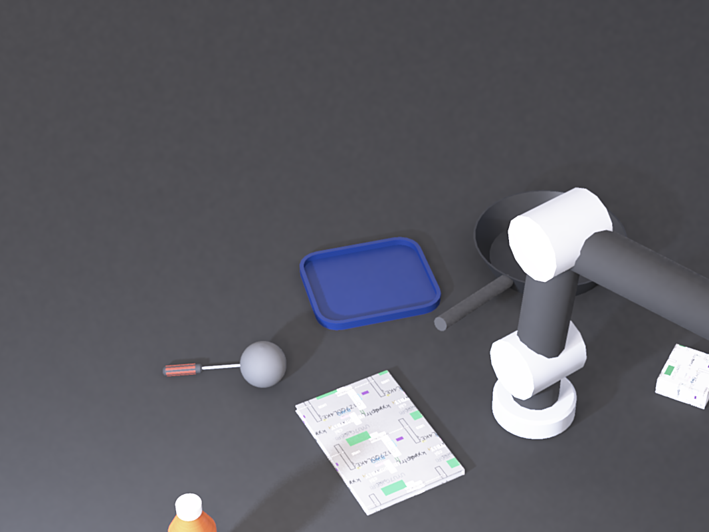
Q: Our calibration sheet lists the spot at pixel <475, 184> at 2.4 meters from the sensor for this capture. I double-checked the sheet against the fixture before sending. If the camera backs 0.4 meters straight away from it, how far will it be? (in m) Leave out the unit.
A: 2.8
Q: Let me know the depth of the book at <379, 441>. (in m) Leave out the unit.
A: 2
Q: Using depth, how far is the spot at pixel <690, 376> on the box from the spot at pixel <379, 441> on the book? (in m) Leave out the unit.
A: 0.4
